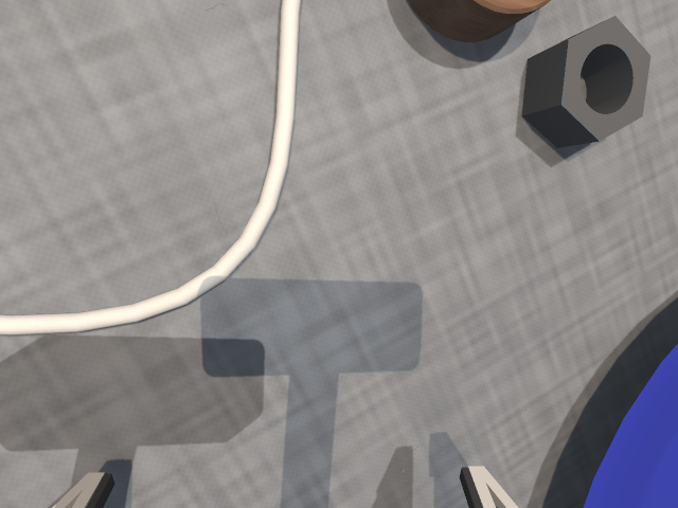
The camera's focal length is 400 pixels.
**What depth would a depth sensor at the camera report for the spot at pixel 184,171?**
10.9 centimeters.

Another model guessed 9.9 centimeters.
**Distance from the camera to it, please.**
10.9 centimeters.

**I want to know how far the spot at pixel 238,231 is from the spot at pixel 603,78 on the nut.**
13 centimeters.

